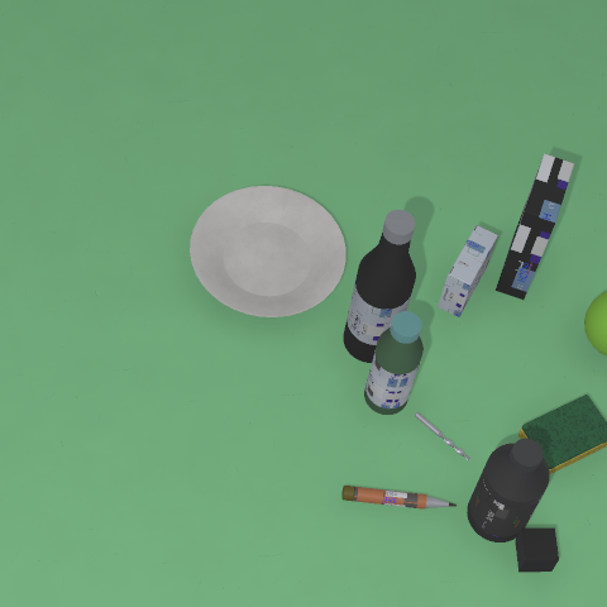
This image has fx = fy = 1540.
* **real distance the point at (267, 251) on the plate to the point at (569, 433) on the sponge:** 0.39 m
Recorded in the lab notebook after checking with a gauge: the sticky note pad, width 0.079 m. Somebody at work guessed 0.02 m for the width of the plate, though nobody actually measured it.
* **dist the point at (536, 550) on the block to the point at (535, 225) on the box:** 0.34 m
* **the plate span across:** 0.17 m
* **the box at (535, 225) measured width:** 0.04 m
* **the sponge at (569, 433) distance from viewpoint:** 1.63 m
